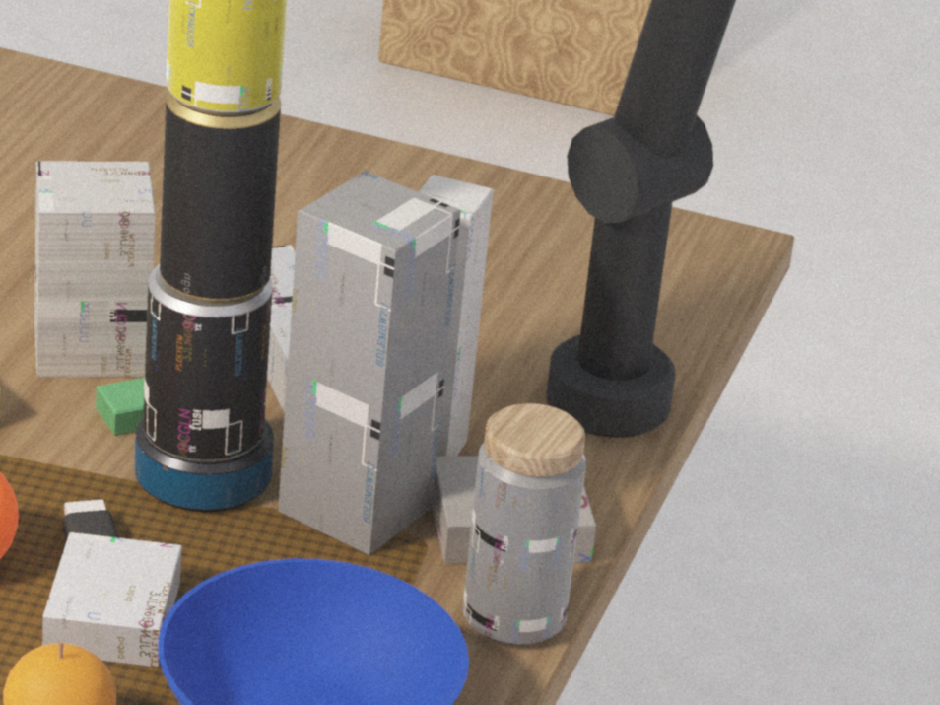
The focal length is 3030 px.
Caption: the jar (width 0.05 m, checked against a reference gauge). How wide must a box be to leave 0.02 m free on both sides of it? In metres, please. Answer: 0.09 m
